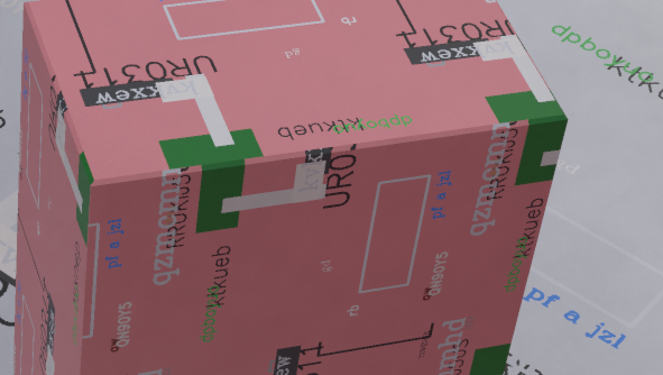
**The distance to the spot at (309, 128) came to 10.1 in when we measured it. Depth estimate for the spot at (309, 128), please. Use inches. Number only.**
10.1

